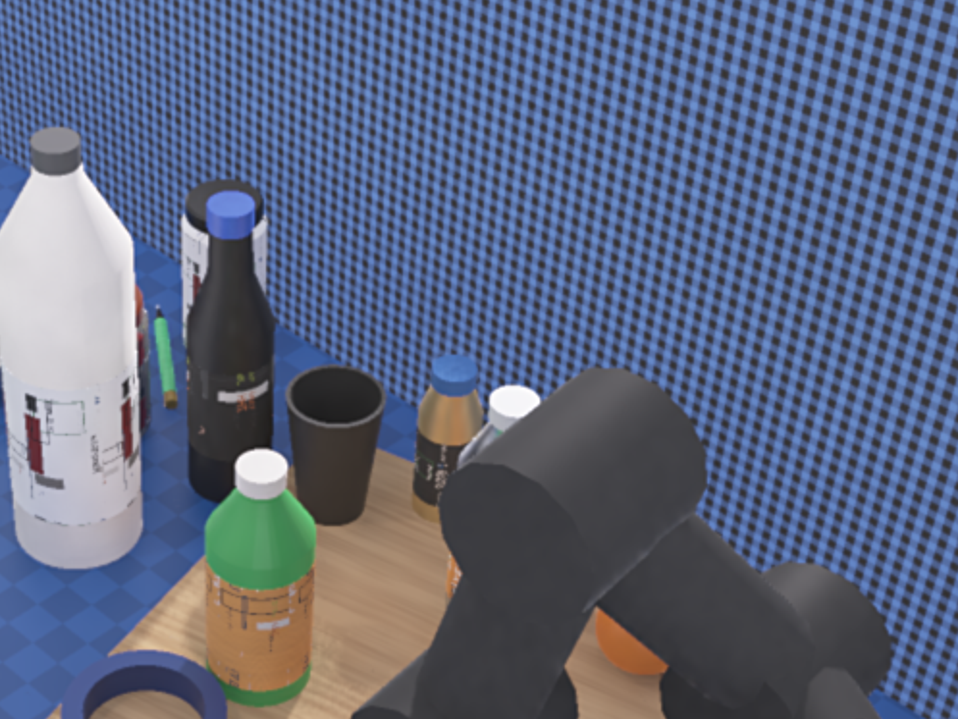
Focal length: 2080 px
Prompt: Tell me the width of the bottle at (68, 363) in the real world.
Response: 9 centimeters

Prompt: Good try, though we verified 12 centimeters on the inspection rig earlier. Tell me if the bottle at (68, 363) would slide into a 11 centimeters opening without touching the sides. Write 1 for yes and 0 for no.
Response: 0

